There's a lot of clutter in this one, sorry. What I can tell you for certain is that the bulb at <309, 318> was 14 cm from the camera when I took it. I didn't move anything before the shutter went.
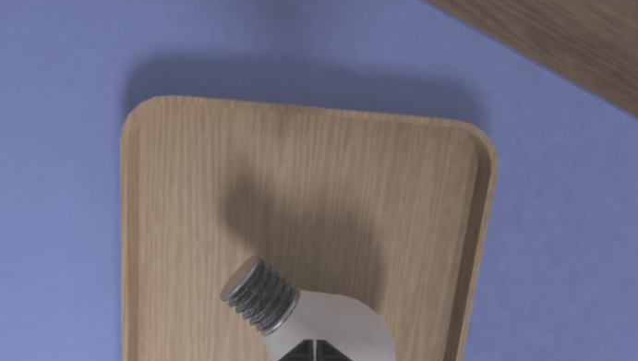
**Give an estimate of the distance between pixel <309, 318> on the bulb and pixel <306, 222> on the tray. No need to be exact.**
4 cm.

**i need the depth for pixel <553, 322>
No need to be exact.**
18 cm.

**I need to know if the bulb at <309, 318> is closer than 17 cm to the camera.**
Yes.

